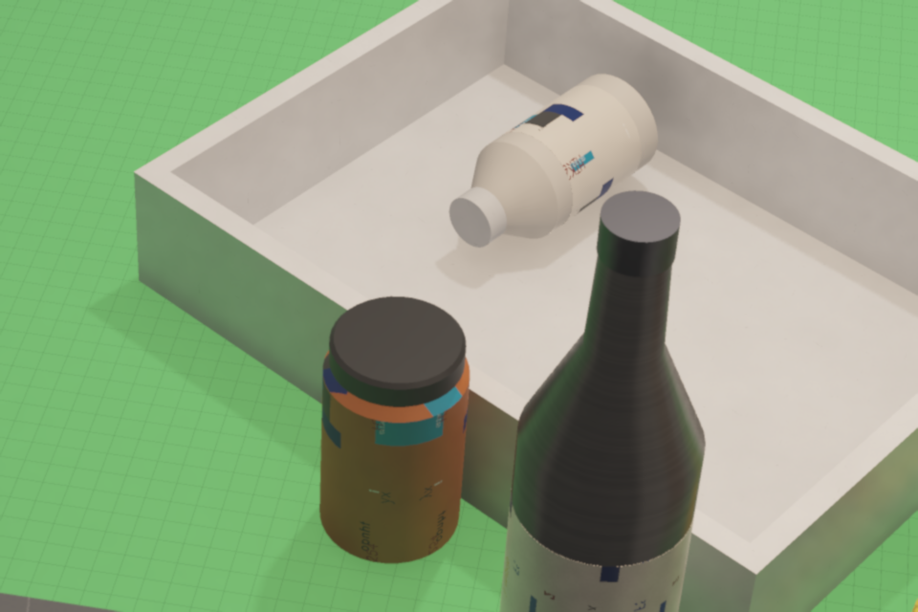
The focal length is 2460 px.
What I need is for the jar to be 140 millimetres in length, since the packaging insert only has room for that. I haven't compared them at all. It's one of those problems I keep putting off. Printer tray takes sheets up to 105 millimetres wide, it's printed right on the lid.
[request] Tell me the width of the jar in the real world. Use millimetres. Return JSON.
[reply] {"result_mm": 67}
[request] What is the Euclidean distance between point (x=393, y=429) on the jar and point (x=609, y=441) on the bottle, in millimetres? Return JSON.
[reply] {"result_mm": 183}
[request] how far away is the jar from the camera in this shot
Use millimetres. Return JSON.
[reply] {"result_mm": 1115}
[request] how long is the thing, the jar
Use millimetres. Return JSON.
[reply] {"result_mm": 130}
